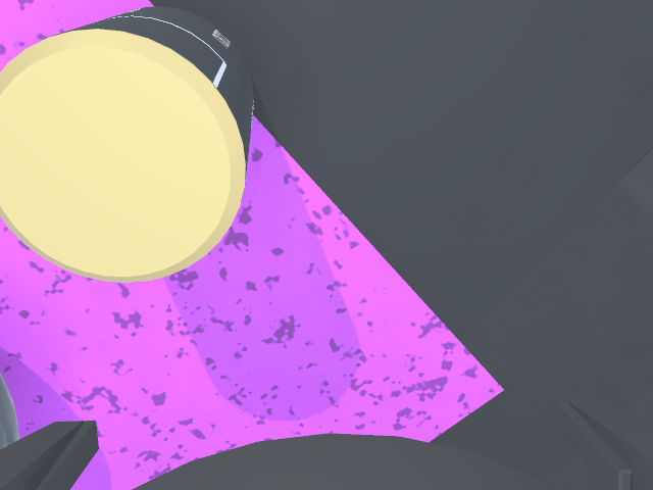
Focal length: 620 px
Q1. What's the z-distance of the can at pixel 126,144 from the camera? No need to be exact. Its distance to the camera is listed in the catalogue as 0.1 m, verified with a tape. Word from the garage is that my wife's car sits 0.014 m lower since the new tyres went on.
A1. Depth: 0.1 m.

